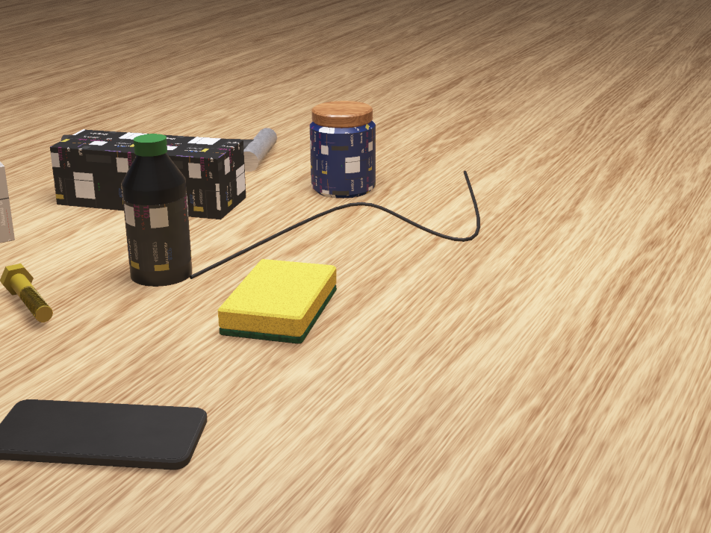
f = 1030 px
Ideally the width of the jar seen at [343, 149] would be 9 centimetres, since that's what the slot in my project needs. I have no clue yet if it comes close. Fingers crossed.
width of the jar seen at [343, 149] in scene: 7 centimetres
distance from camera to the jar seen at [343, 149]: 115 centimetres
